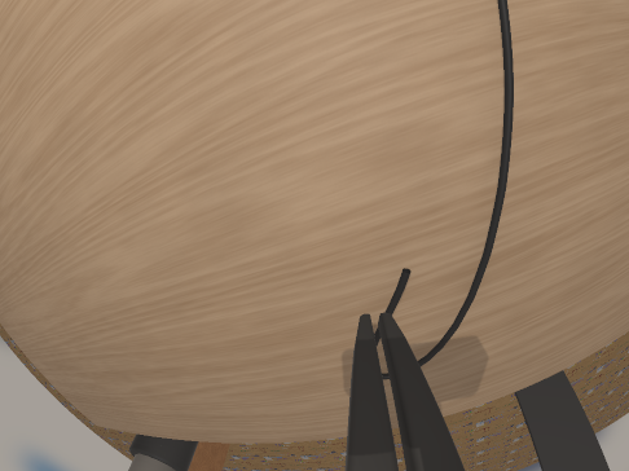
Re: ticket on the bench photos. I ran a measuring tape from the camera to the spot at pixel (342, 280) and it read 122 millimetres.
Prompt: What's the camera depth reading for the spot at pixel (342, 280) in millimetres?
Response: 122 millimetres.

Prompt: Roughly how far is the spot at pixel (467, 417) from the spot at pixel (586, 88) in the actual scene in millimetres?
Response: Approximately 1853 millimetres.

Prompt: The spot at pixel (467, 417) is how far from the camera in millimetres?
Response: Approximately 1385 millimetres.

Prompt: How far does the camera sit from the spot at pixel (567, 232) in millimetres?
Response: Approximately 104 millimetres.

